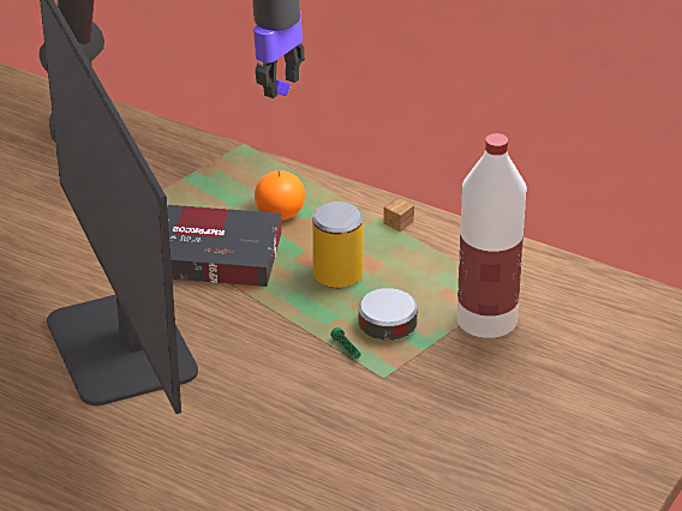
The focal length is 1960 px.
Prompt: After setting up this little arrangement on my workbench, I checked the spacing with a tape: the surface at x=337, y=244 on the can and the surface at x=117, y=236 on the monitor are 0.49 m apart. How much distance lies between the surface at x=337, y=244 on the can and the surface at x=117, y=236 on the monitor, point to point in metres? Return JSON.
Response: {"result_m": 0.49}

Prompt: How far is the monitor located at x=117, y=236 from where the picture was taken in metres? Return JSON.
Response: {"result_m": 3.42}

